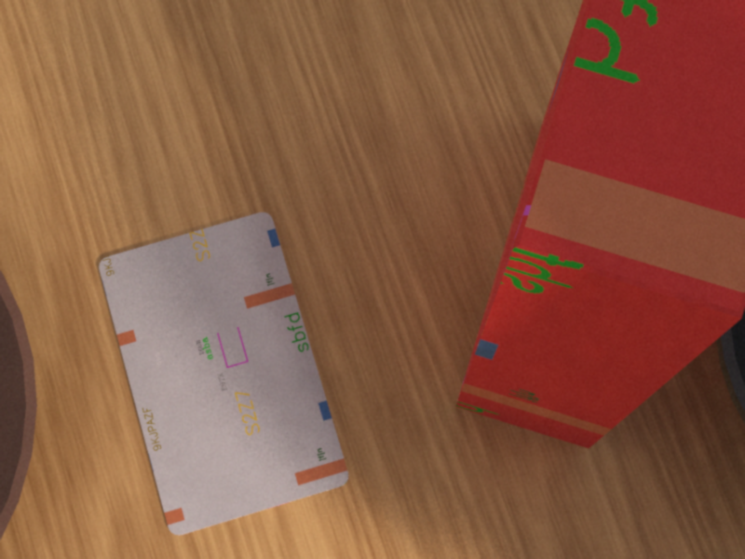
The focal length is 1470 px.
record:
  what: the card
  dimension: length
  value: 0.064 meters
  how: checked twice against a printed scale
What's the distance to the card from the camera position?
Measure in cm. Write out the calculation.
True span ≈ 6.4 cm (your figure)
Edges: (181, 236), (261, 509)
Span in pixels = √((261 - 181)² + (509 - 236)²) = 284 px
Distance from the camera = focal length × true span / span in pixels = 1470 × 6.4 / 284 = 33.1 cm
